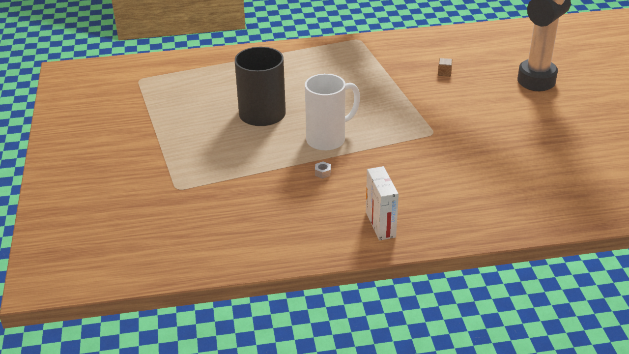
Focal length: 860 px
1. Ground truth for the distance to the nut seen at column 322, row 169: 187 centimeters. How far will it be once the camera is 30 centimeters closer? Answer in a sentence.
That would be 157 centimeters.
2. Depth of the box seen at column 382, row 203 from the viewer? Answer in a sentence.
Relative to the camera, the box seen at column 382, row 203 sits at a depth of 165 centimeters.
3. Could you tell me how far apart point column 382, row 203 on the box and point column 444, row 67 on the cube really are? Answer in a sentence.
Measured point to point, point column 382, row 203 on the box and point column 444, row 67 on the cube are 66 centimeters apart.
